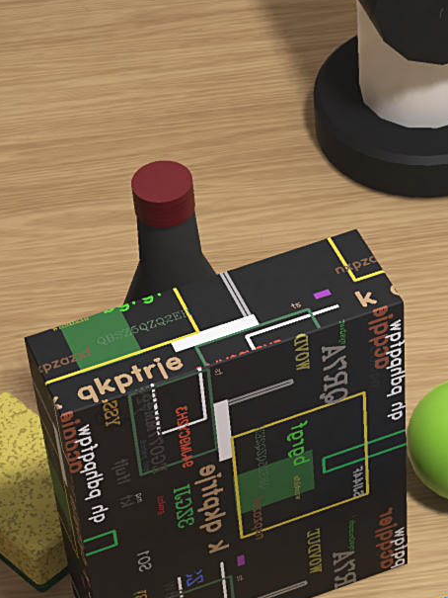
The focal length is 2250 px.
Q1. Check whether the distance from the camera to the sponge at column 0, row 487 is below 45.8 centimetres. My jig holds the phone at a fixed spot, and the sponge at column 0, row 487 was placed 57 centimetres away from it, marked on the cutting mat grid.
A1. no

